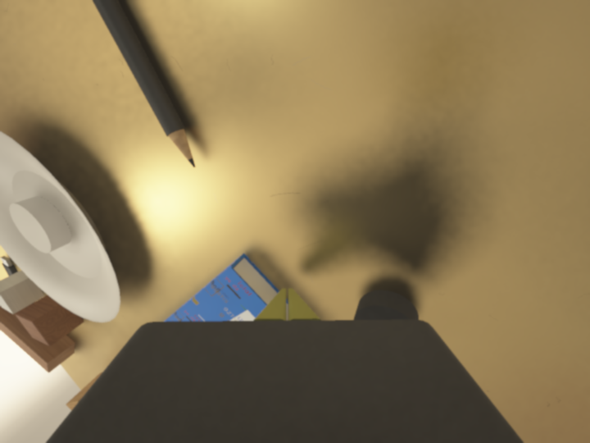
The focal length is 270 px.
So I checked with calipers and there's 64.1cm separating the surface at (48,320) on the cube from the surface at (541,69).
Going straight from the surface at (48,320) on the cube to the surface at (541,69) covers 64.1cm.
